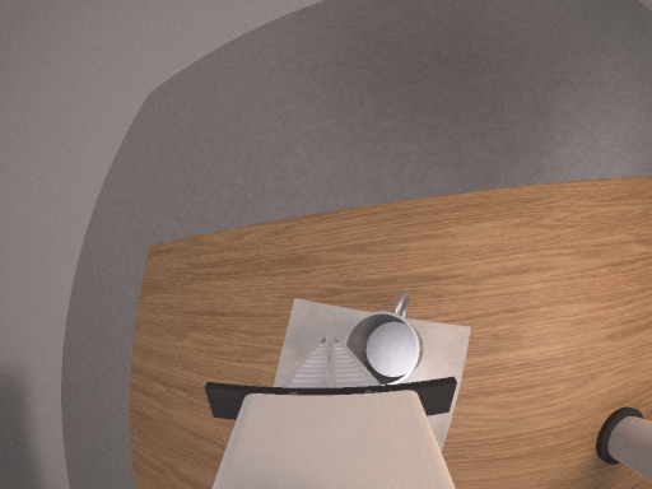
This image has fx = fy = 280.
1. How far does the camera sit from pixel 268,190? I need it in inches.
I'd say 73.3 in.
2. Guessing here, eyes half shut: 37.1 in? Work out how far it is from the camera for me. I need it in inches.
Close to 73.3 in.
